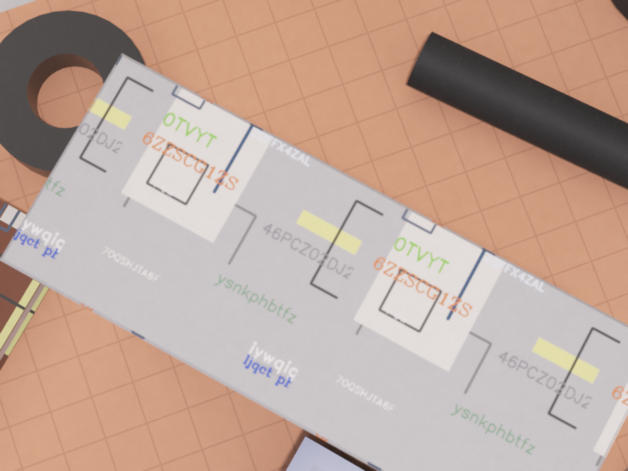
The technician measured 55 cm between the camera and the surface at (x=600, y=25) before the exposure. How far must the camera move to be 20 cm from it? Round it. 35 cm.
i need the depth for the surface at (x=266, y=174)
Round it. Approximately 32 cm.
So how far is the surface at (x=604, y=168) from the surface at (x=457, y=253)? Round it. Approximately 22 cm.
